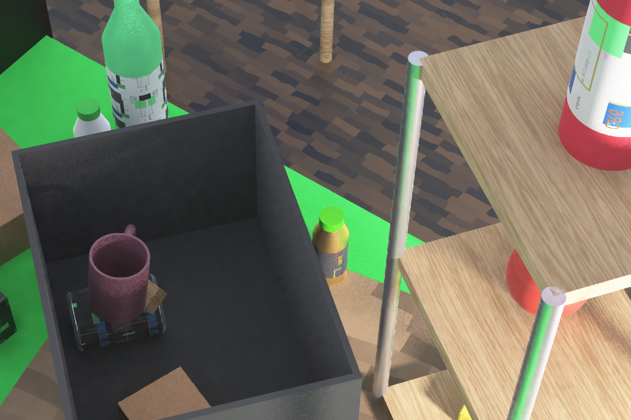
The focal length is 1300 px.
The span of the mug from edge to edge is 0.07 m.
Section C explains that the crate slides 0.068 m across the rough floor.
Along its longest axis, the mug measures 0.1 m.
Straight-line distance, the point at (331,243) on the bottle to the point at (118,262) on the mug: 0.27 m.
